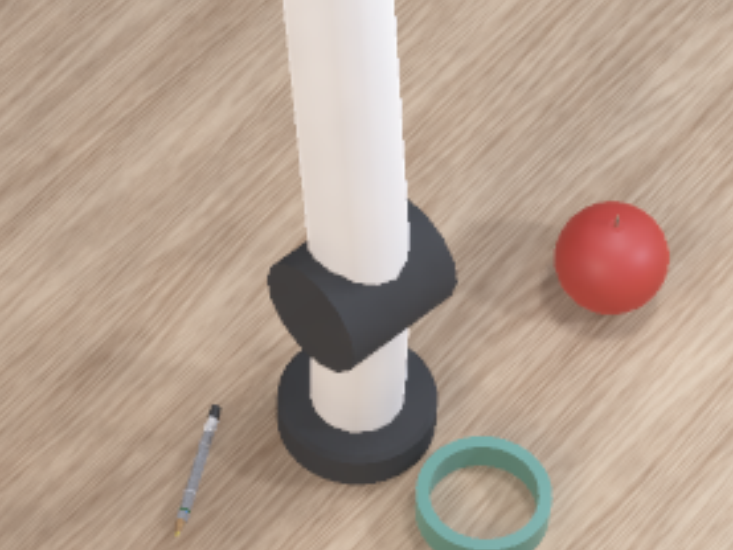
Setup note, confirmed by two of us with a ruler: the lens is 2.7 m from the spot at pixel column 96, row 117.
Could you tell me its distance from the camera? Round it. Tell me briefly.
2.7 m.
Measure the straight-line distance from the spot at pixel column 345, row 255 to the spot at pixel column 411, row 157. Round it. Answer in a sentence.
It comes to 0.4 m.
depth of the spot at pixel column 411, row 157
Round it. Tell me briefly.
2.7 m from the camera.
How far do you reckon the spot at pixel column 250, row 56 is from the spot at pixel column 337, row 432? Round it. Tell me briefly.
Straight line: 0.5 m.
